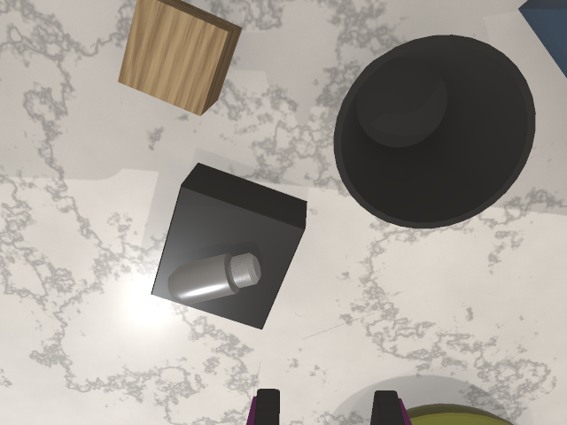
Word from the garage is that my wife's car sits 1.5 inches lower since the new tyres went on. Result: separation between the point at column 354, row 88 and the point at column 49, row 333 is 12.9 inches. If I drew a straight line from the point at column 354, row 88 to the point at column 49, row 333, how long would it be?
12.9 inches
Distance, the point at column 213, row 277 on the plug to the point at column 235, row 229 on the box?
Approximately 1.3 inches
